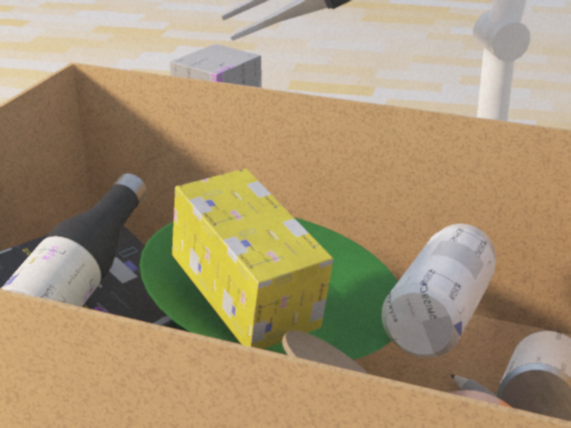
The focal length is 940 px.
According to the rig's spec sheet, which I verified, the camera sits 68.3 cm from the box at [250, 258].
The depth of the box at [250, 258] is 68.3 cm.
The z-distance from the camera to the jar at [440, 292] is 72.1 cm.
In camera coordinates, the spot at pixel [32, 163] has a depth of 97.1 cm.
